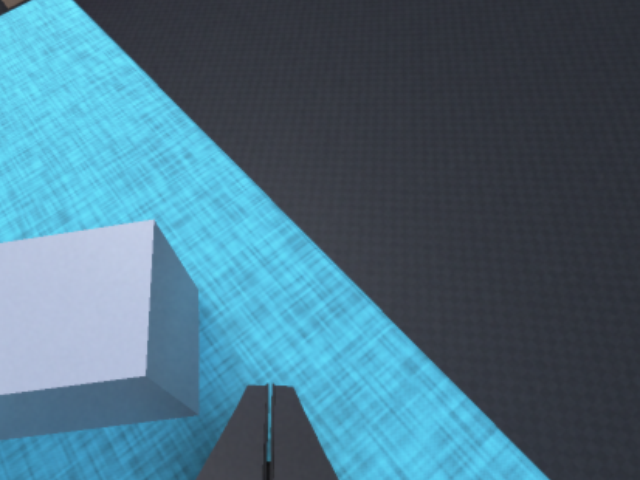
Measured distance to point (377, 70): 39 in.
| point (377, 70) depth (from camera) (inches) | 39 |
